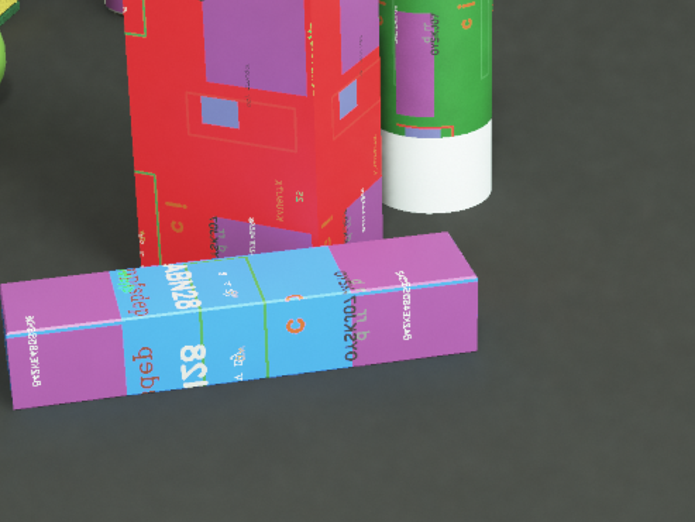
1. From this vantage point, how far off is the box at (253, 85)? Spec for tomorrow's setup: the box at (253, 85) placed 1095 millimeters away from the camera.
The box at (253, 85) sits about 854 millimeters away.
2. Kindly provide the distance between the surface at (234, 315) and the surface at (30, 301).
Approximately 86 millimeters.
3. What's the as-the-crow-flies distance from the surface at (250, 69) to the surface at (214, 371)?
Close to 129 millimeters.
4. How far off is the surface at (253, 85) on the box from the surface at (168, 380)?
Around 131 millimeters.
